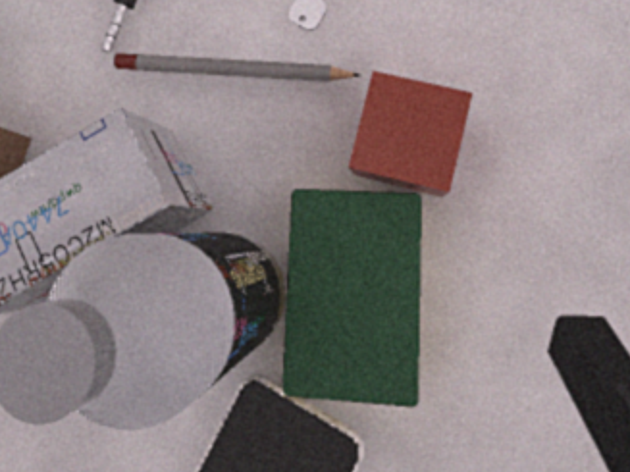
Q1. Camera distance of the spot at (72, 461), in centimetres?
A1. The spot at (72, 461) sits about 37cm away.

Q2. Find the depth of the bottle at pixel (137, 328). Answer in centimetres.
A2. It's 19.6cm away.

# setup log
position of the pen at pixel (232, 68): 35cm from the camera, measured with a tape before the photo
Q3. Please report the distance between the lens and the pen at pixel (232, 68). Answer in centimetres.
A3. The camera is 35cm from the pen at pixel (232, 68).

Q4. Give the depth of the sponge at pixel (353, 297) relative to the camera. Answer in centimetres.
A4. That's 32.1cm.

